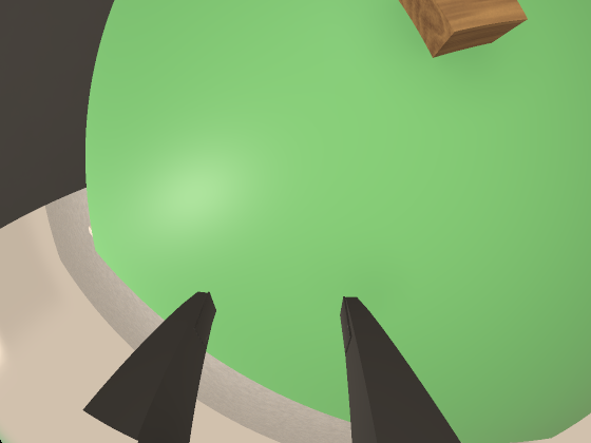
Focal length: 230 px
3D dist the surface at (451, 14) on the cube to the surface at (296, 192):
117 mm
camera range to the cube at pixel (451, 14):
45 mm
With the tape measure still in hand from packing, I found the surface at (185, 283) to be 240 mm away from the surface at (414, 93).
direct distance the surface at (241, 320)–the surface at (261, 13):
238 mm
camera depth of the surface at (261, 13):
96 mm
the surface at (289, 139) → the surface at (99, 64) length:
242 mm
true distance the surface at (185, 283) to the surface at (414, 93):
240 mm
